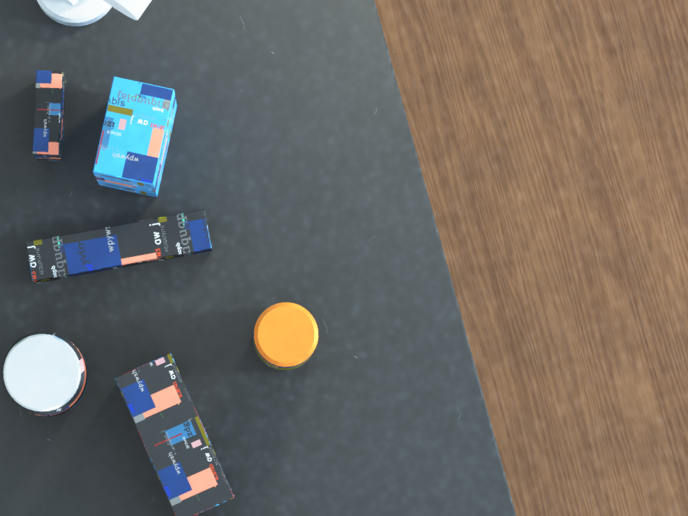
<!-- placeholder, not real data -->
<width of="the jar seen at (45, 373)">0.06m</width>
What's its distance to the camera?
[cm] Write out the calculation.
True size ≈ 9.0 cm
Edge pixels: (13, 343), (74, 404)
Apparent size = √((74 - 13)² + (404 - 343)²) = 86 px
Focal length ≈ 3350 px
Depth = focal length × true size / apparent size = 3350 × 9.0 / 86 = 350.6 cm
